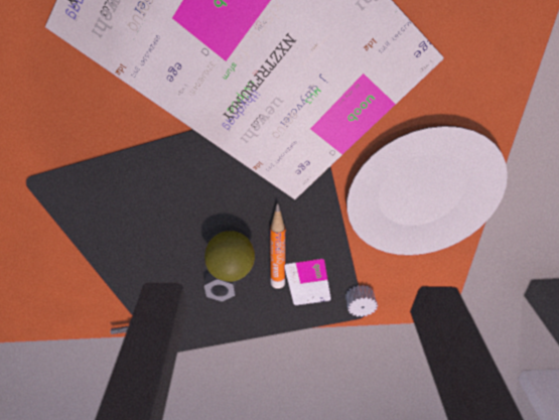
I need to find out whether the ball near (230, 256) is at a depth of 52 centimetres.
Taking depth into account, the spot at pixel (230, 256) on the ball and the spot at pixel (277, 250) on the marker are 7 centimetres apart.
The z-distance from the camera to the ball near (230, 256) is 42 centimetres.
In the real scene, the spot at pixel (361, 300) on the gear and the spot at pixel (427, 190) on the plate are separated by 18 centimetres, point to point.
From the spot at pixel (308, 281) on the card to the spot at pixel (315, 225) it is 10 centimetres.
